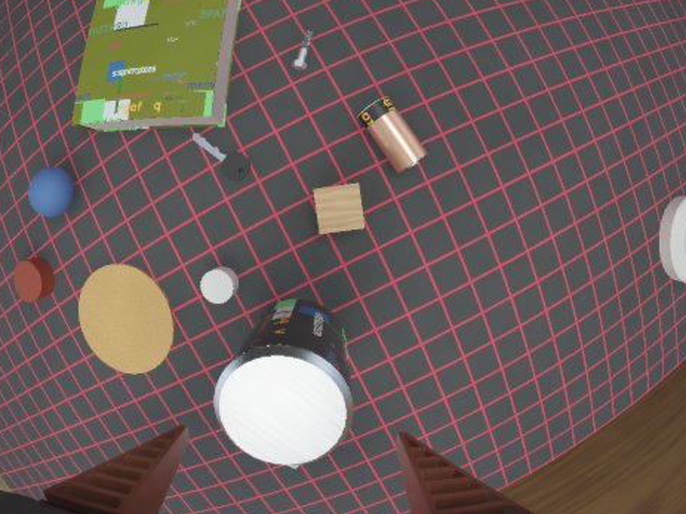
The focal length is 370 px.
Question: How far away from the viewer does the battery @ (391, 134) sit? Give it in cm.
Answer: 24.4 centimeters

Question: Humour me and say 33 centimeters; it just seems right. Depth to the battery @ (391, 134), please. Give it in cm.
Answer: 24.4 centimeters

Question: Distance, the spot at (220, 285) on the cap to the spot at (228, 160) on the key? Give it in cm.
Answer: 9.3 centimeters

